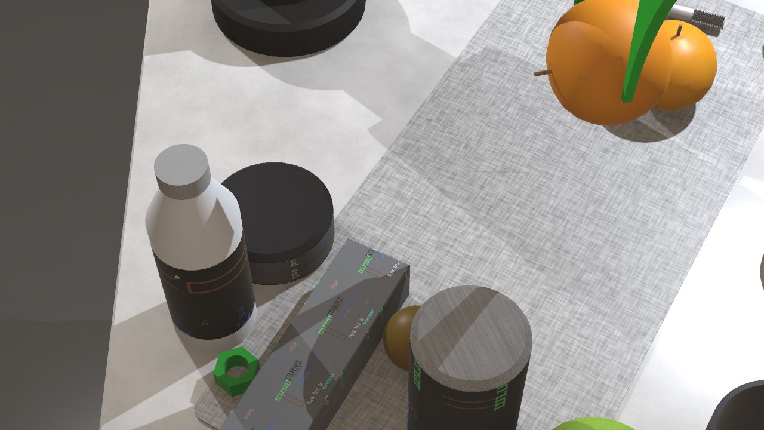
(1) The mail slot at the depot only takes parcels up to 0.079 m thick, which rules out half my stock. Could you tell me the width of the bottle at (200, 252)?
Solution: ~0.05 m
